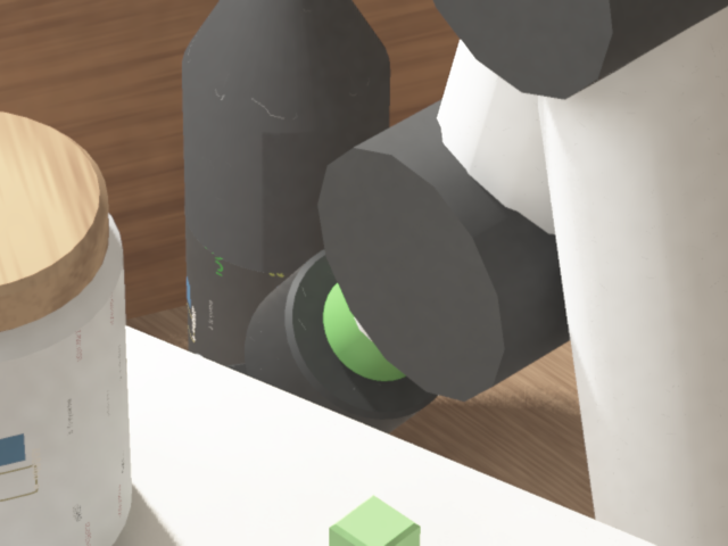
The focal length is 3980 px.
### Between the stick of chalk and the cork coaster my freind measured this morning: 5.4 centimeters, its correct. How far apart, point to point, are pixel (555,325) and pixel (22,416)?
32.6 centimeters

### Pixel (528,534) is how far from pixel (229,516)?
7.9 centimeters

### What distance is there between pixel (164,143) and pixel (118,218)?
4.5 centimeters

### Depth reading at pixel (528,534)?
104.5 centimeters

